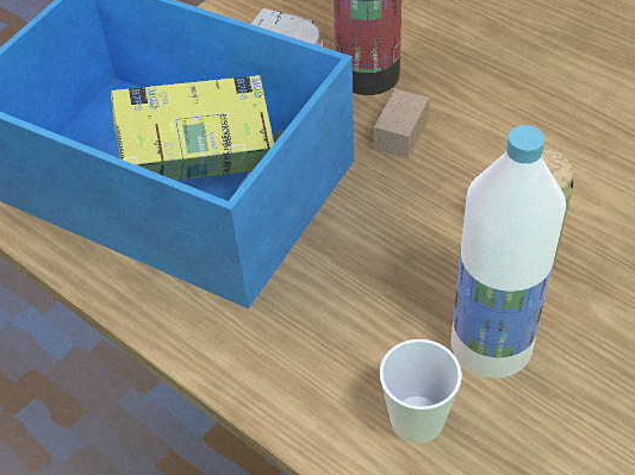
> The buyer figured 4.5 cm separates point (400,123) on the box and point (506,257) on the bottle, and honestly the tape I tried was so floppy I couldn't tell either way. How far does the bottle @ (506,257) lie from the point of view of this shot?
About 85.1 cm from the camera.
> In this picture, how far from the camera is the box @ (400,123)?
Its depth is about 120 cm.
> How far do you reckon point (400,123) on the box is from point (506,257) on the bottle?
Around 39 cm, point to point.
